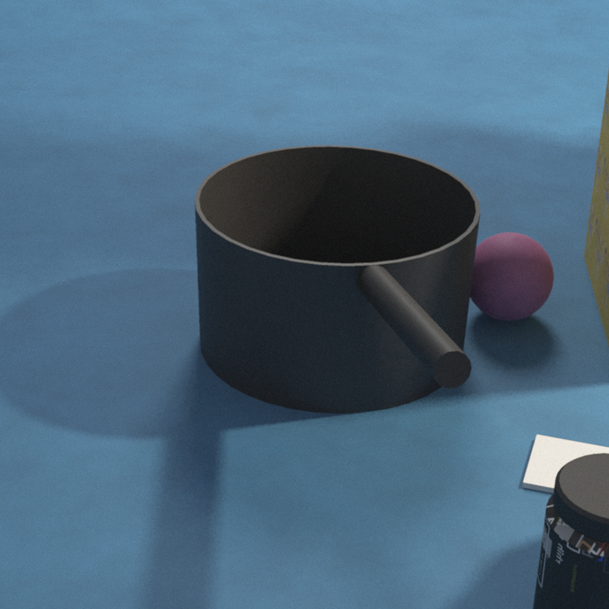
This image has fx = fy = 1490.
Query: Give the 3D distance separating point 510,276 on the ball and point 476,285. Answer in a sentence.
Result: A straight line from point 510,276 on the ball to point 476,285 would be 1.1 inches long.
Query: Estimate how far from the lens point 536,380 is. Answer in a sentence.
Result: The camera sees point 536,380 at a depth of 41.8 inches.
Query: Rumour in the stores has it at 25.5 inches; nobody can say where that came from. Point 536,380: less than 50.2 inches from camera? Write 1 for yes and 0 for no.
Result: 1
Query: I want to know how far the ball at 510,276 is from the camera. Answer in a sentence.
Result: The range from the camera to the ball at 510,276 is 43.1 inches.
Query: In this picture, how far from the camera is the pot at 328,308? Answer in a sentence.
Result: Seen from the camera, the pot at 328,308 lies at a depth of 38.4 inches.
